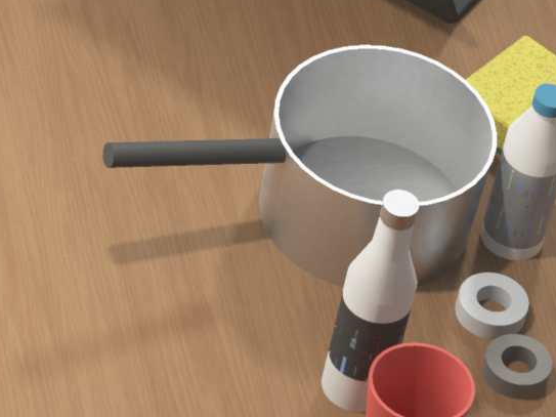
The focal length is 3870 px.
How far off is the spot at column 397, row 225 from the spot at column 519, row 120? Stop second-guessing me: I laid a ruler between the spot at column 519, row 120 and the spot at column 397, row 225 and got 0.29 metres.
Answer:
0.29 metres
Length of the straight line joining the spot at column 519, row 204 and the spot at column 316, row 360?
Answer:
about 0.26 metres
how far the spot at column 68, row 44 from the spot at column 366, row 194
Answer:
about 0.35 metres
